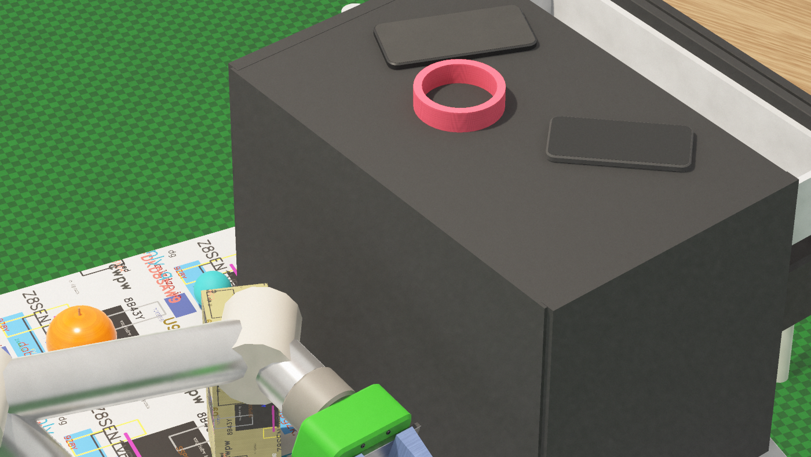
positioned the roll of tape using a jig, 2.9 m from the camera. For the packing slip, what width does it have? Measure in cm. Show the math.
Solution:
Distance from the camera = 290.0 cm (given)
Edge pixels: (413, 95), (505, 95)
Size in pixels = 505 - 413 = 92 px
Focal length ≈ 2870 px
True size = distance from the camera · size in pixels / focal length = 290.0 · 92 / 2870 = 9.3 cm
